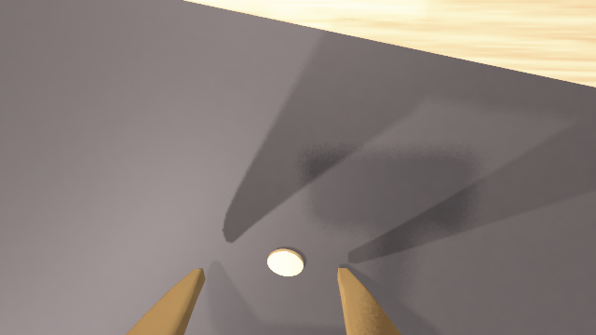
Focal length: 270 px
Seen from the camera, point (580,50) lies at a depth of 77 mm.
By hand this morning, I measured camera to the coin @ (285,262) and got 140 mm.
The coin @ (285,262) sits 140 mm from the camera.
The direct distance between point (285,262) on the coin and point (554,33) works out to 133 mm.
